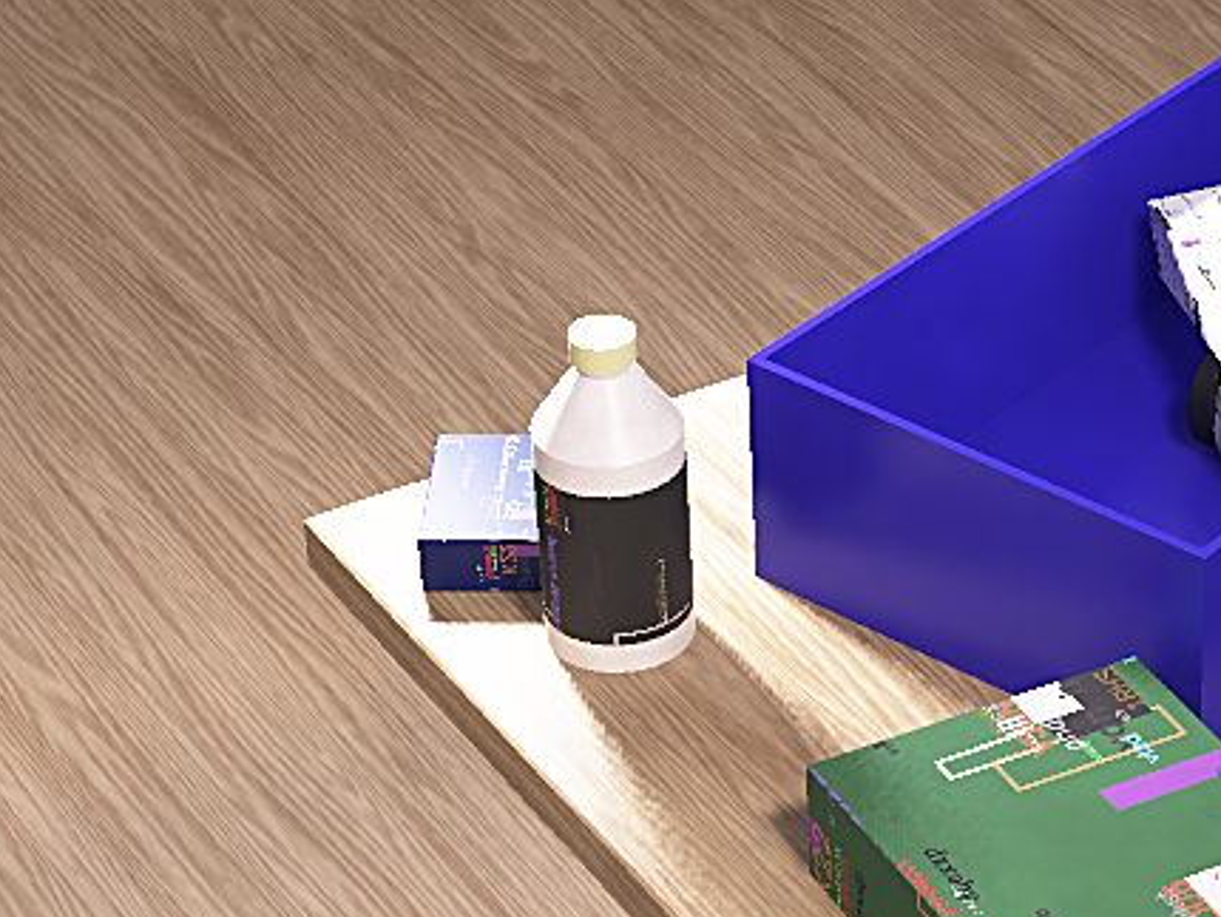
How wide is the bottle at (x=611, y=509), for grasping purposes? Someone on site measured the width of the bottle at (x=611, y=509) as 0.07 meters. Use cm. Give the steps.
Physical span = 7.0 cm (from the question)
There's nothing to calculate: the width is 7.0 cm.
